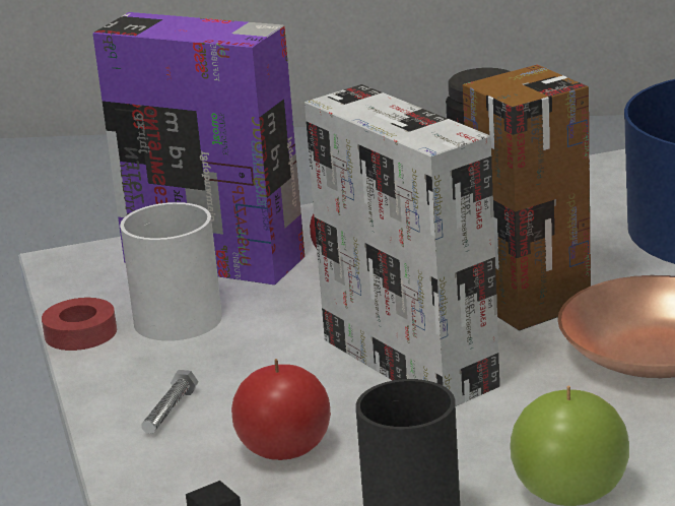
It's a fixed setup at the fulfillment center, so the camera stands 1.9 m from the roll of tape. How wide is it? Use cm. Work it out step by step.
Depth = 190.0 cm (given)
Opposite edges: (43, 329), (115, 317)
Size in the image = √((115 - 43)² + (329 - 317)²) = 73 px
Focal length ≈ 1770 px
Real size = depth · size in the image / focal length = 190.0 · 73 / 1770 = 7.8 cm
